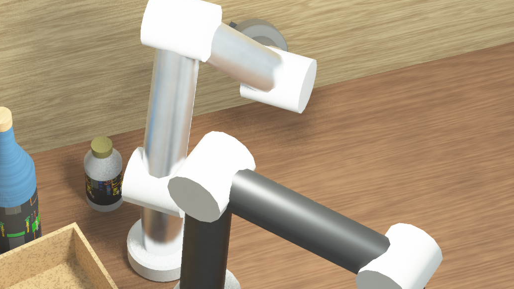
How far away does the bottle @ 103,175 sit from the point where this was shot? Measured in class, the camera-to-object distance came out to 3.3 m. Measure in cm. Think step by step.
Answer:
Depth = 330.0 cm, as given
So the depth is 330.0 cm.
